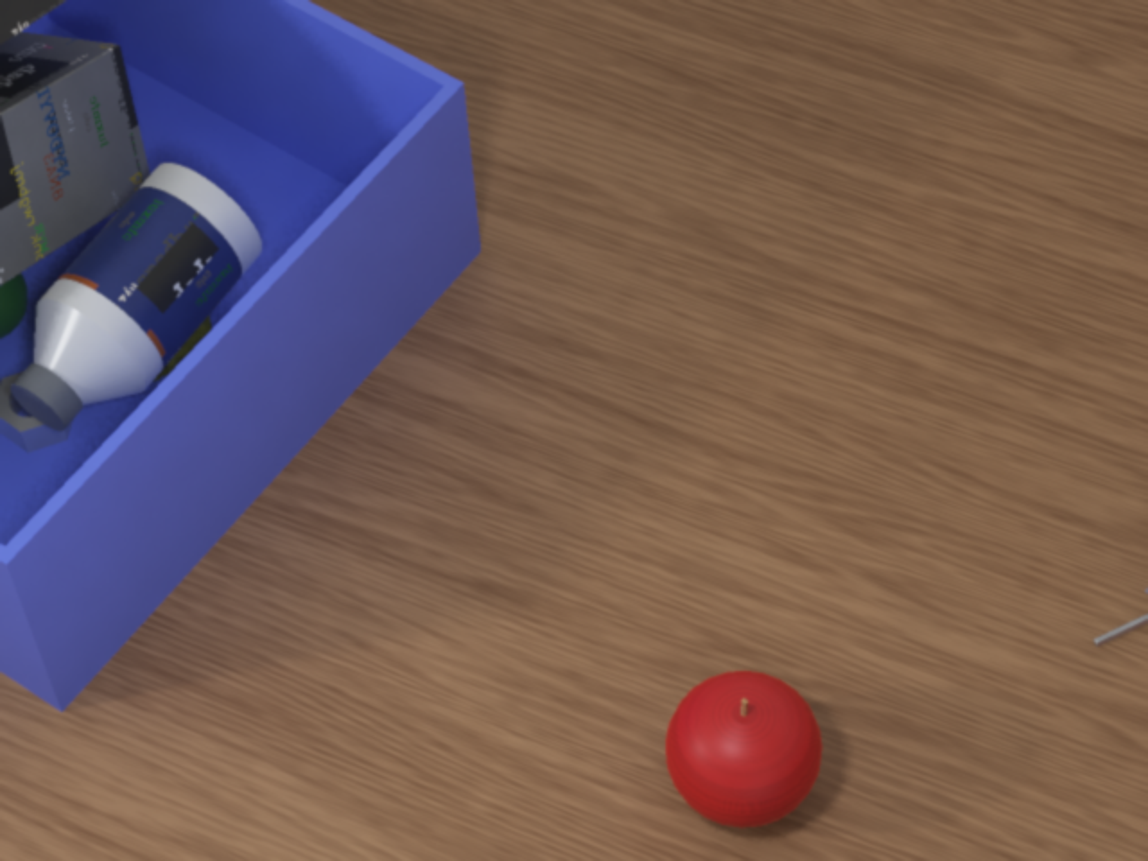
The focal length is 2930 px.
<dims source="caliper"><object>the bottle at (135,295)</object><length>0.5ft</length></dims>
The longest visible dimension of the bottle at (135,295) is 0.5ft.
